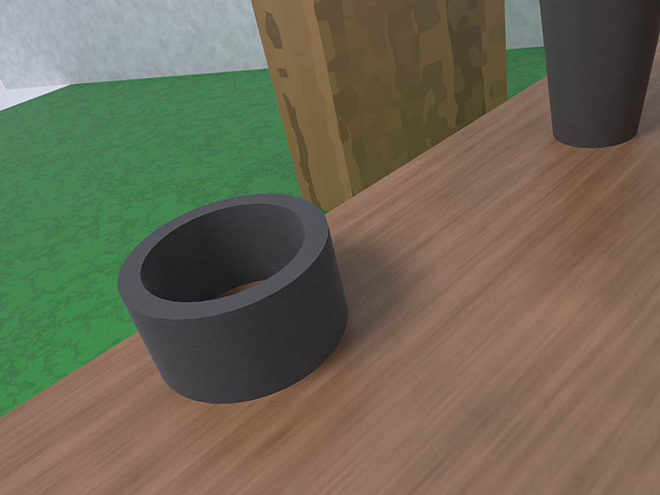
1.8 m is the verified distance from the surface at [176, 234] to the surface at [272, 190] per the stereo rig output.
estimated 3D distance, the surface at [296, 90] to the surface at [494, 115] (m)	1.278
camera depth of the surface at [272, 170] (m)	2.211
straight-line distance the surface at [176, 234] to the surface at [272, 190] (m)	1.8
